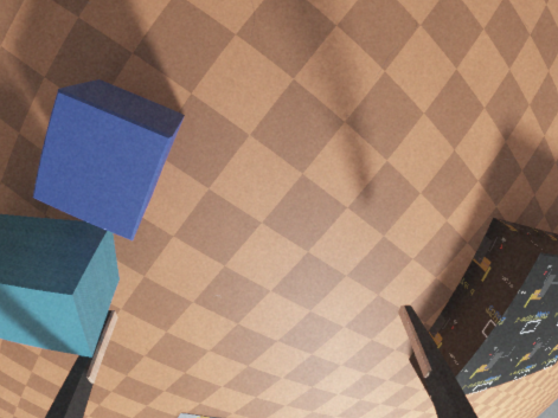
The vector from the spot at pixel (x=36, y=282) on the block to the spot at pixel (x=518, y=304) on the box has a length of 19.4 centimetres.
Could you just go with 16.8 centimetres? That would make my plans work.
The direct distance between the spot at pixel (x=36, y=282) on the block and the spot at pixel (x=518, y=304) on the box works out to 19.4 centimetres.
